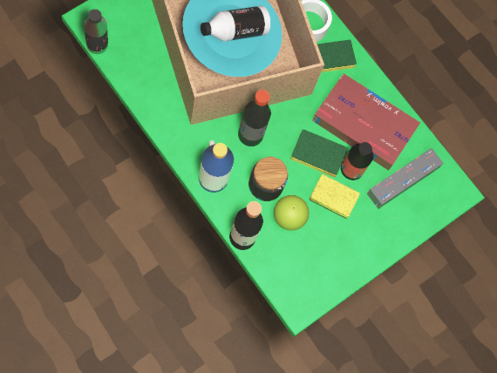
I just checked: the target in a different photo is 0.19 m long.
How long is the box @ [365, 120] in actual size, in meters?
0.2 m
